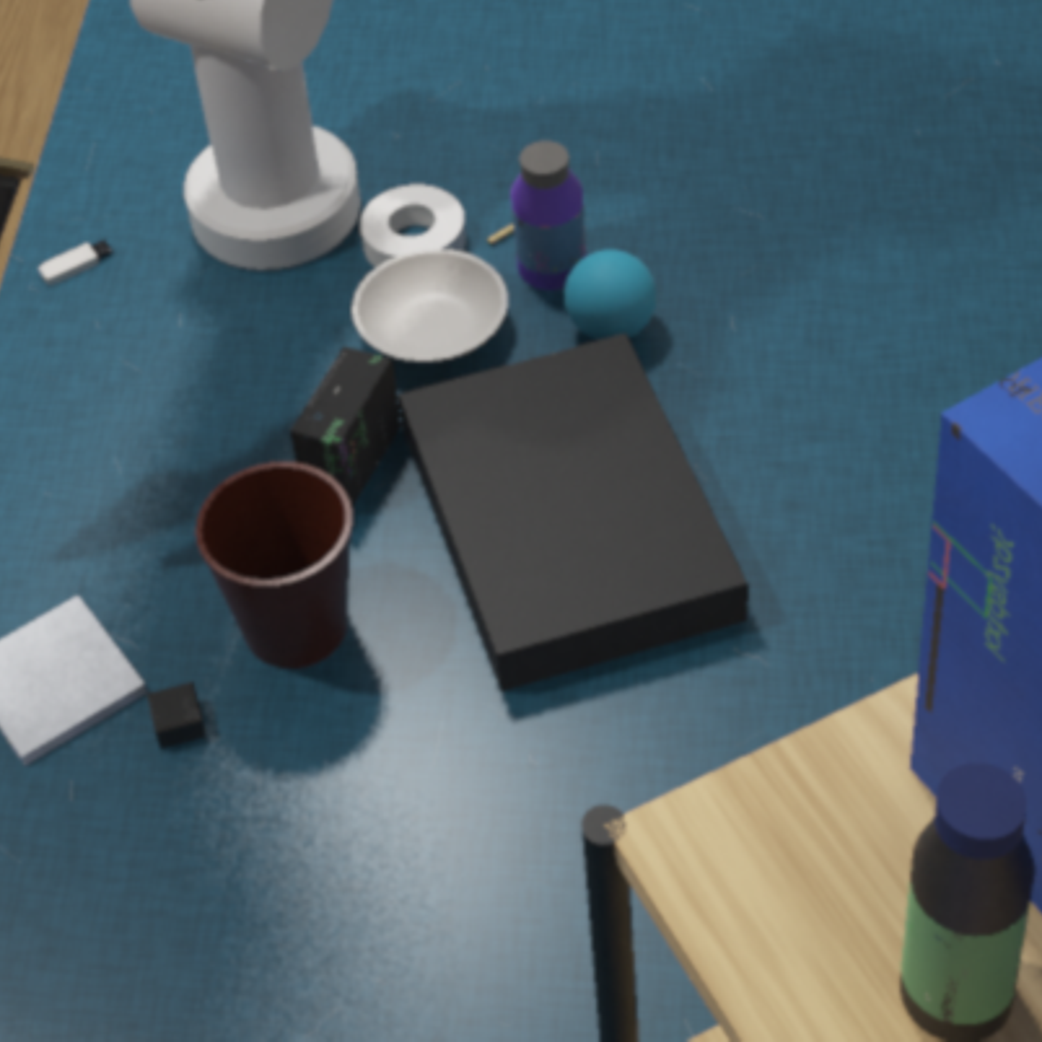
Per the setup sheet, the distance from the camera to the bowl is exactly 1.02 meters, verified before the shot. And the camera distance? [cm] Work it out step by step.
Distance ≈ 102.0 cm (your figure)
There's nothing to calculate: the depth is 102.0 cm.
